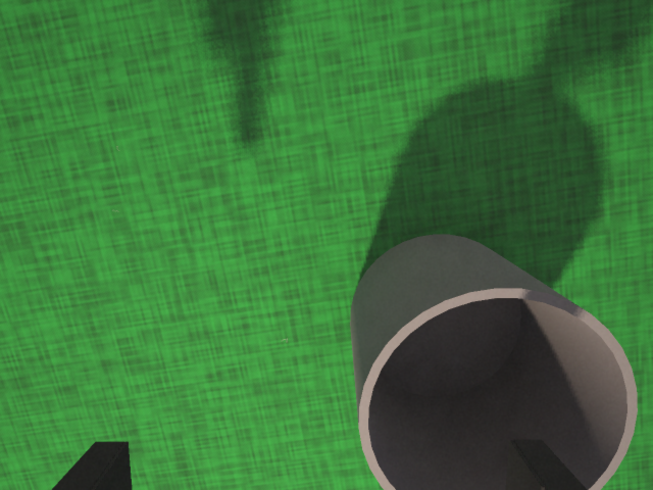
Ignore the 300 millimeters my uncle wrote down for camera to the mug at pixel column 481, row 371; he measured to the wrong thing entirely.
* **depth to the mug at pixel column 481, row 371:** 221 millimeters.
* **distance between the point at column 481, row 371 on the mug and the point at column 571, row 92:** 136 millimeters.
